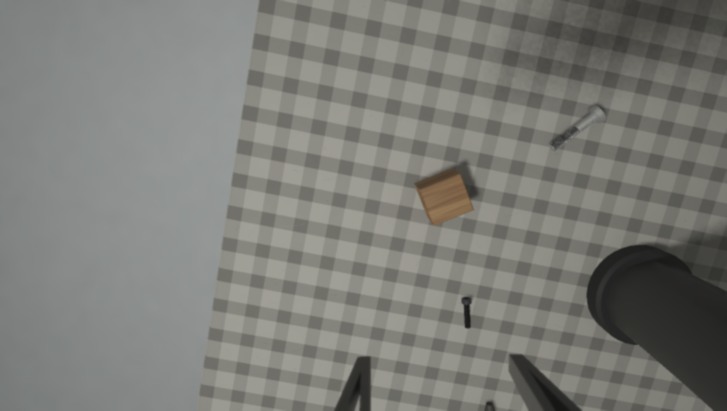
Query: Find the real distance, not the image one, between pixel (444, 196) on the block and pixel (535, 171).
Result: 95 mm
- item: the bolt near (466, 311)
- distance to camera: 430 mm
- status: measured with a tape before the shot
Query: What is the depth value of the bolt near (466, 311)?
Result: 430 mm
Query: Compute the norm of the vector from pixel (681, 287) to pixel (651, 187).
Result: 104 mm
